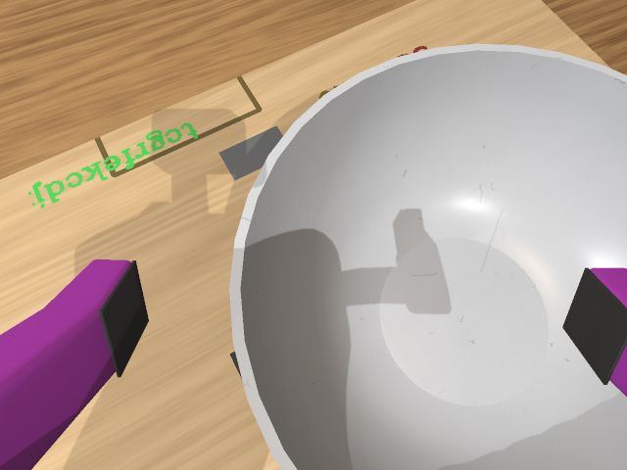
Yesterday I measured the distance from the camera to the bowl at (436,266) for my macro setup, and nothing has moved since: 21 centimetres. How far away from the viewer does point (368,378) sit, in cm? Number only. 18.8
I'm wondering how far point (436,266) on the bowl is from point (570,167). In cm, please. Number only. 7.4
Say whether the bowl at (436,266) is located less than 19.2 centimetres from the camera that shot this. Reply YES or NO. NO
